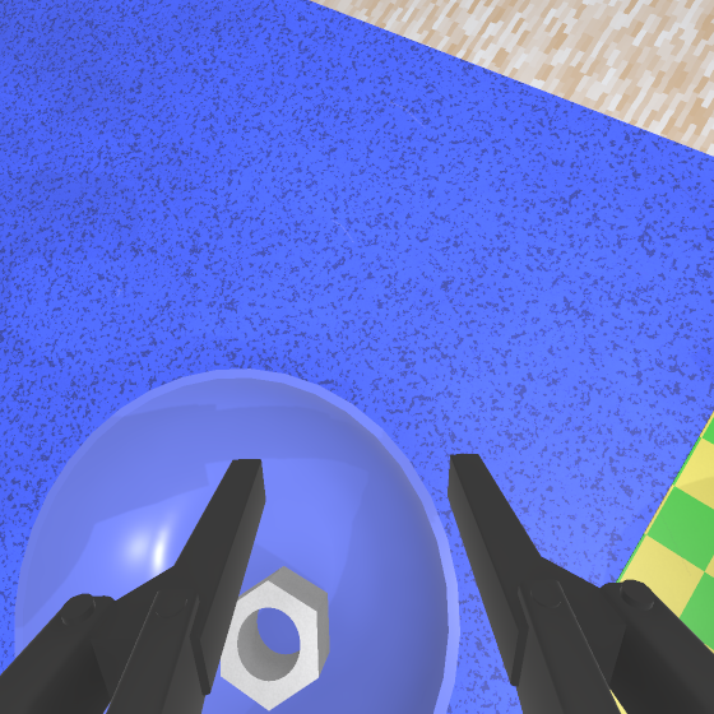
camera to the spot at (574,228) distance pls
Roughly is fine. 17 cm
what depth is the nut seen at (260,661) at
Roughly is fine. 14 cm
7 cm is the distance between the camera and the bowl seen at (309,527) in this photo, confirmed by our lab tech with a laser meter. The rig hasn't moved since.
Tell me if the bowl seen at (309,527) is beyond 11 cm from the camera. no
